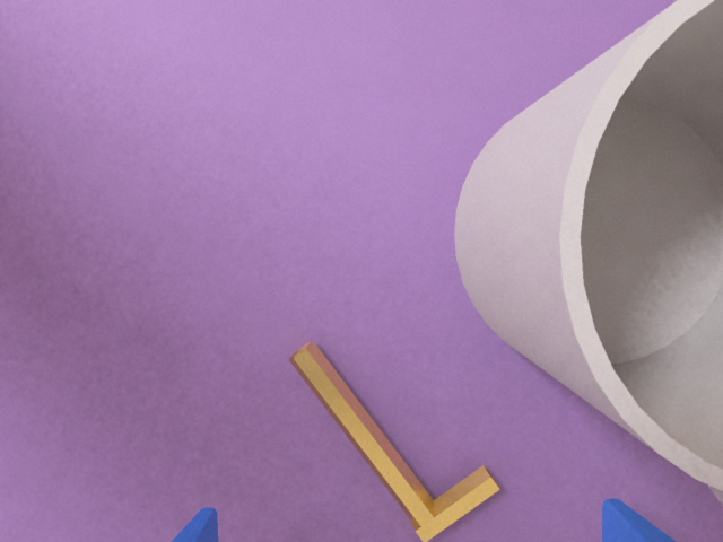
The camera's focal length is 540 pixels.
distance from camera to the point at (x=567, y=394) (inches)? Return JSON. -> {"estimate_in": 6.5}
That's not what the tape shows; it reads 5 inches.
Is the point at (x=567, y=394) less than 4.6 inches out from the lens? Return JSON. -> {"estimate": false}
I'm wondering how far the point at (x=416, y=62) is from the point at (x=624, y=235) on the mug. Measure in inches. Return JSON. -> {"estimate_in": 2.4}
